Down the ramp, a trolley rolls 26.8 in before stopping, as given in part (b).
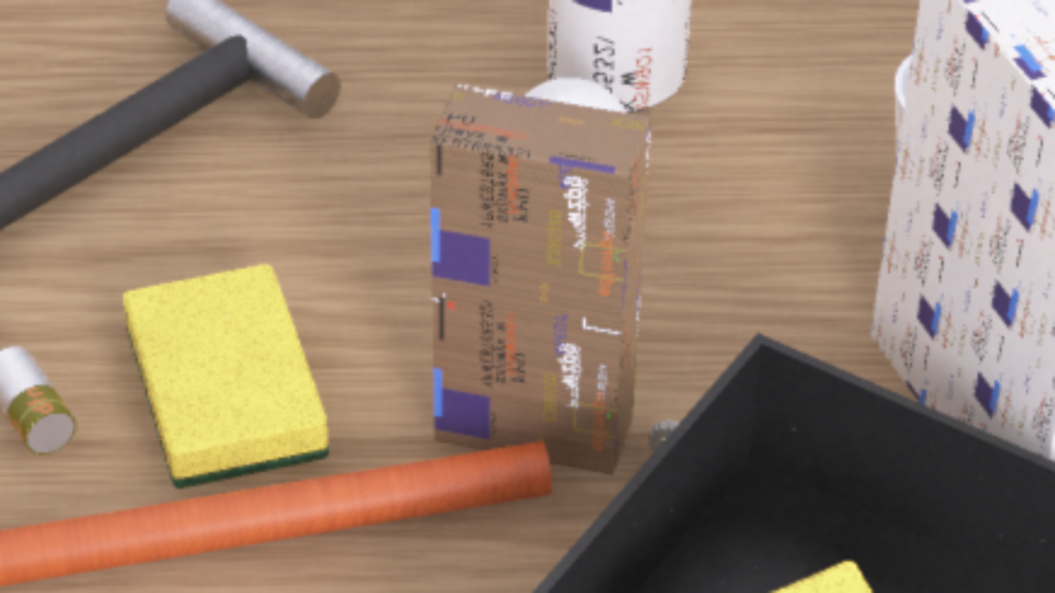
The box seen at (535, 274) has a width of 3.6 in.
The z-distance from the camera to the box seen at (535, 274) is 46.2 in.
